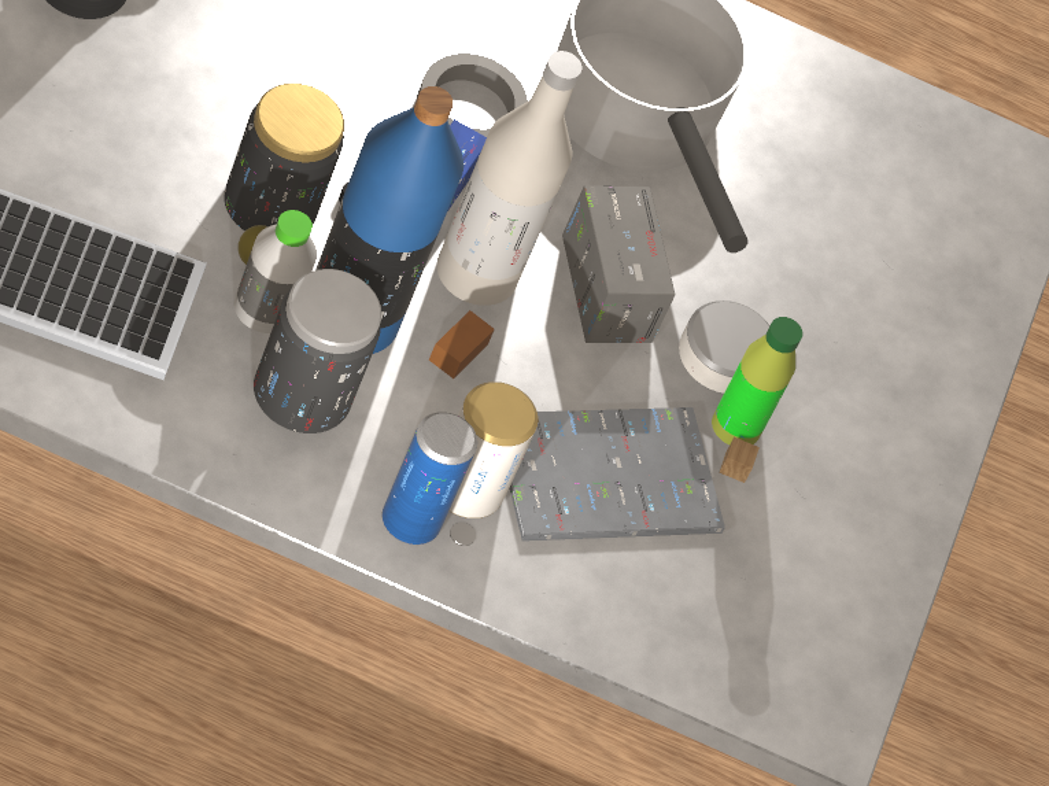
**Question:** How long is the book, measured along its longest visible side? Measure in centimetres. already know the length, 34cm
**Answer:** 34cm

